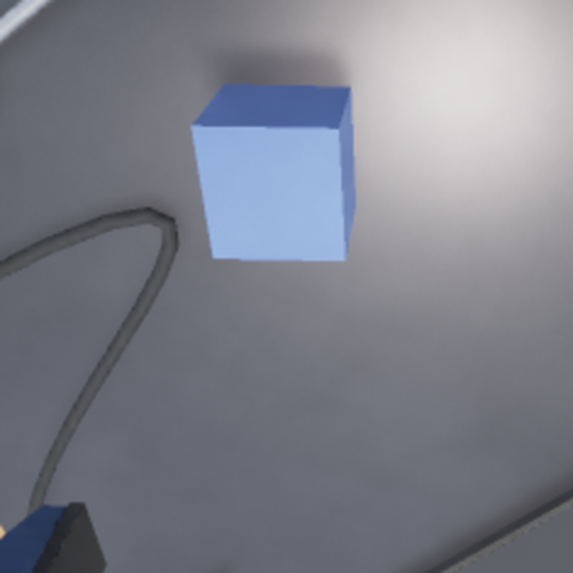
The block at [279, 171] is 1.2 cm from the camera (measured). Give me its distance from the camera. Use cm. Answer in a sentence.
About 19.9 cm, going by the photo. Is 1.2 cm a typo?

